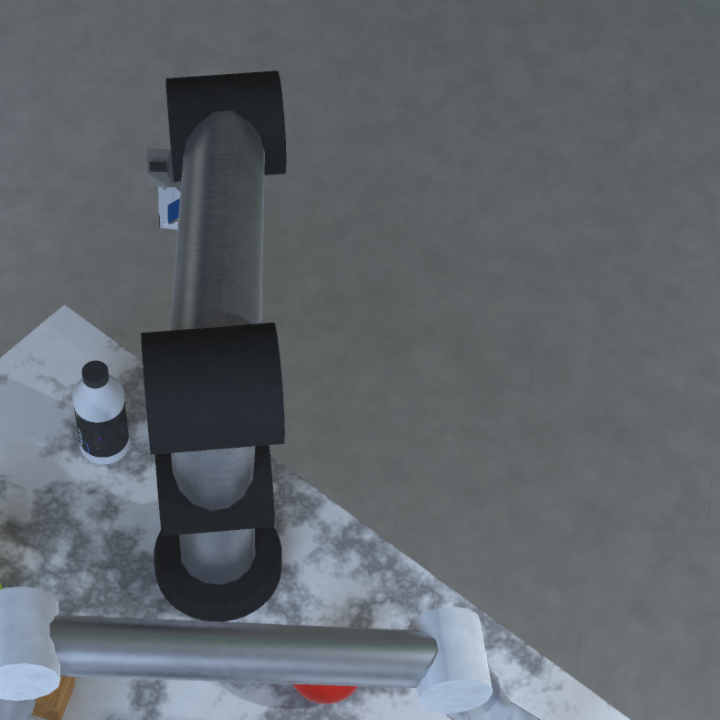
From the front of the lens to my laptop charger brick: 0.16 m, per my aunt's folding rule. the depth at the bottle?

2.15 m

